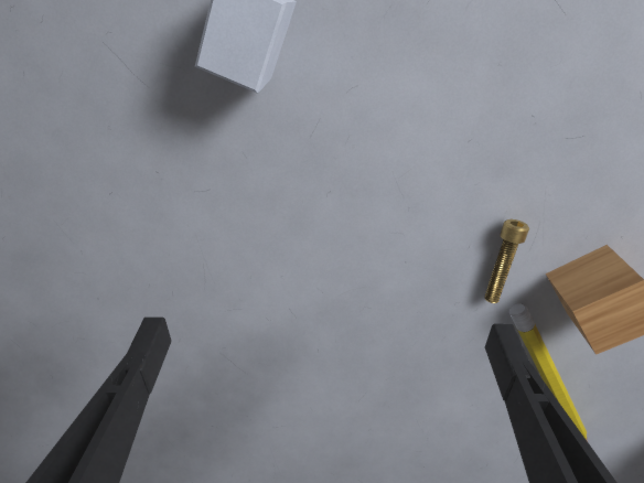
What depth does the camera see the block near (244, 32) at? 154 mm
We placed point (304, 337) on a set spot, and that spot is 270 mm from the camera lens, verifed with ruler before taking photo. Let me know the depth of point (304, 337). 270 mm
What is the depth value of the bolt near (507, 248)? 223 mm
